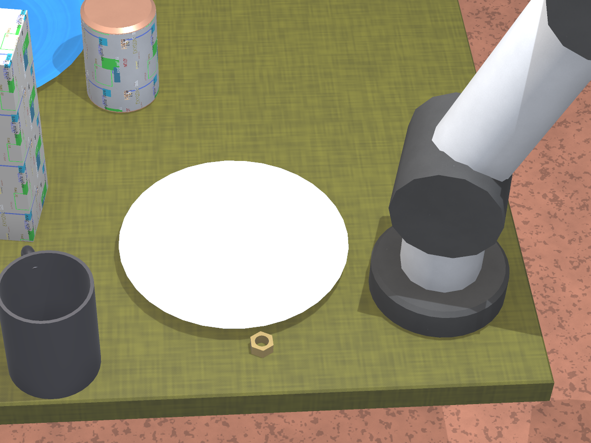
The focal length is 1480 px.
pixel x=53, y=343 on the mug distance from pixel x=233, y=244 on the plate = 24 cm.
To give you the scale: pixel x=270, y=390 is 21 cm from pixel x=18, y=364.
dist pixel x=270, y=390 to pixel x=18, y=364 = 21 cm.
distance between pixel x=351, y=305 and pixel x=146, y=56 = 33 cm.
